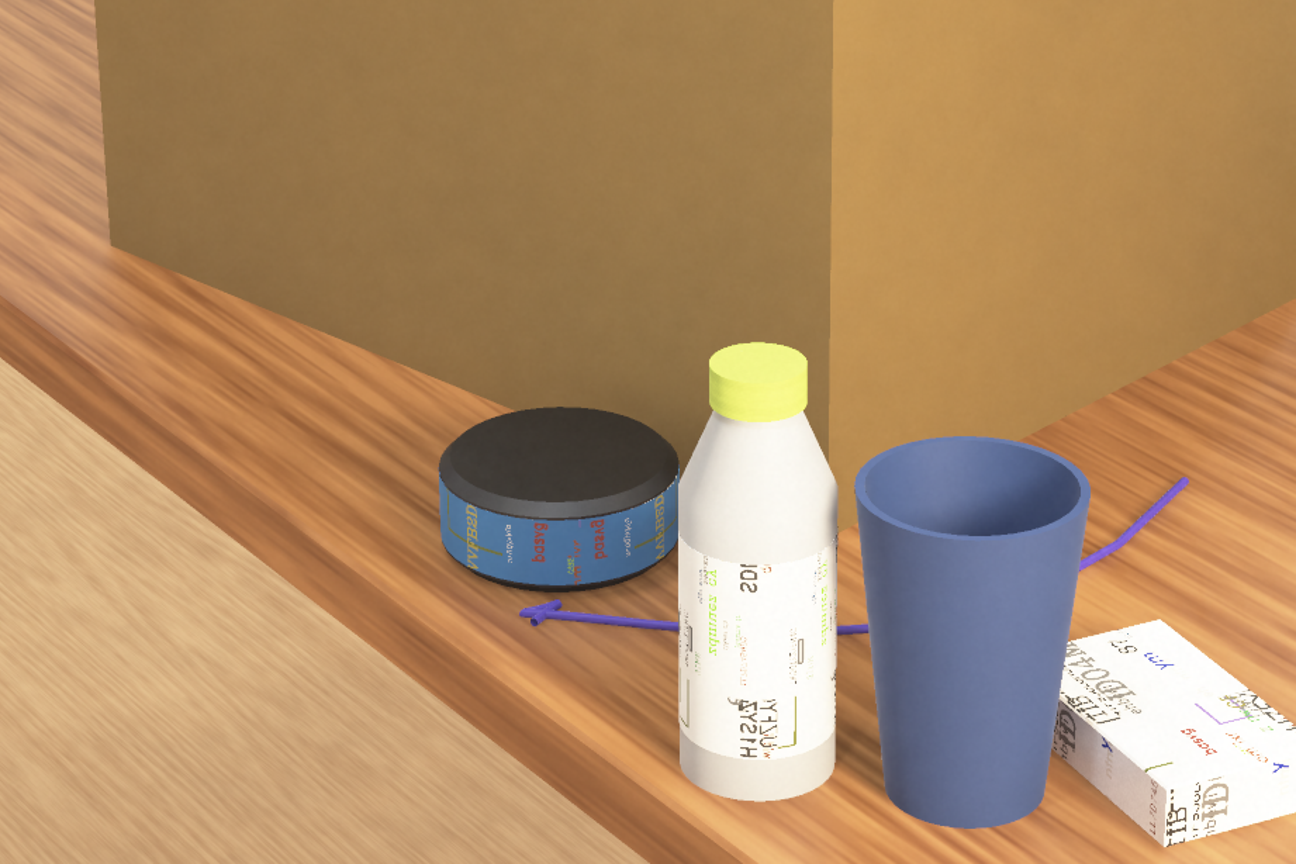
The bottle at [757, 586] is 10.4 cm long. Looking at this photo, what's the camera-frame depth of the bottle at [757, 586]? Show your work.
True span ≈ 10.4 cm (as stated)
Edge pixels: (757, 344), (757, 799)
Span in pixels = 799 - 344 = 455 px
Focal length ≈ 3910 px
Distance = focal length * true span / span in pixels = 3910 * 10.4 / 455 = 89.4 cm
